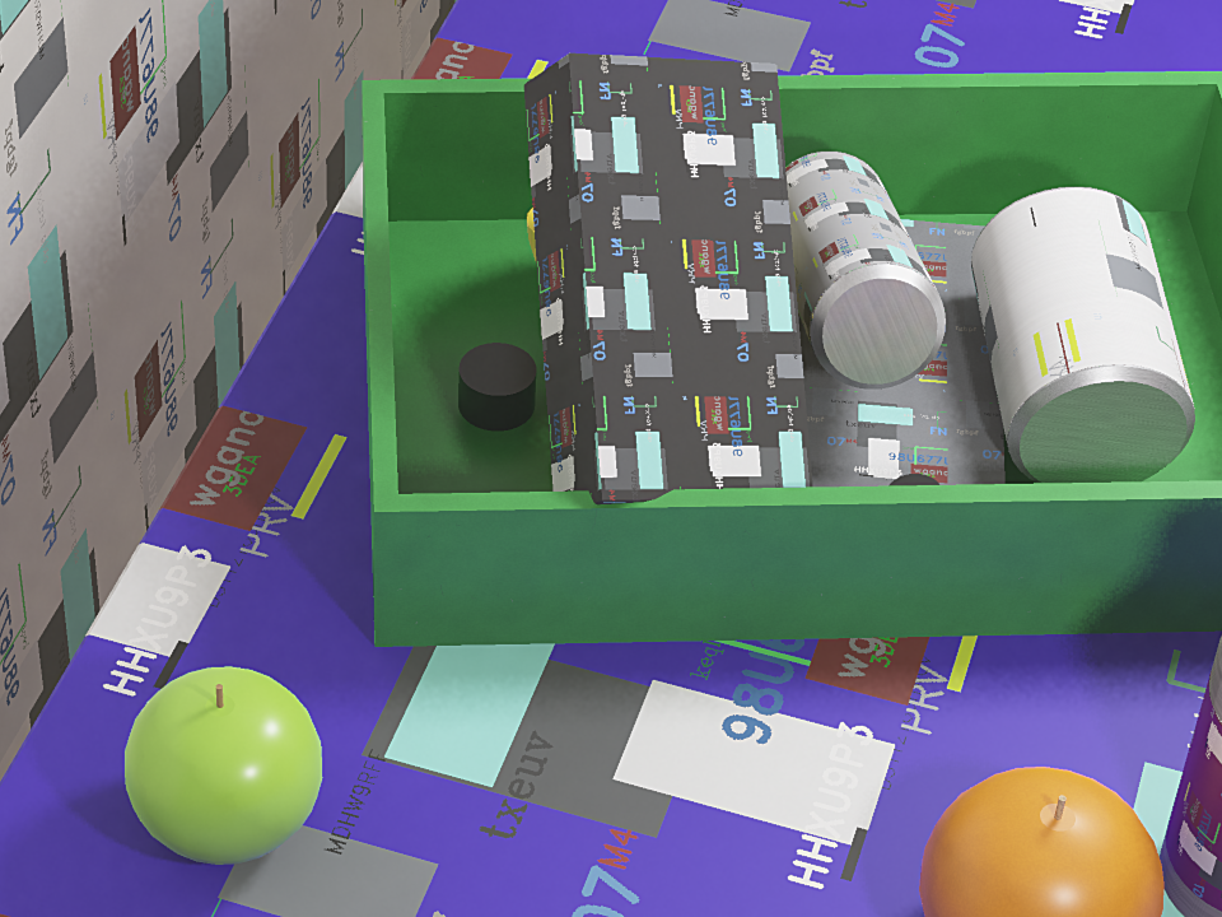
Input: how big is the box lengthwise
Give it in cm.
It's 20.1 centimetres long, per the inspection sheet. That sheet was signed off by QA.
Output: 20.1
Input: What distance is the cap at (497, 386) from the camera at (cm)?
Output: 153.7
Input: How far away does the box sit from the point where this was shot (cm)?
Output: 141.7
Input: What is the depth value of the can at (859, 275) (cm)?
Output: 143.8
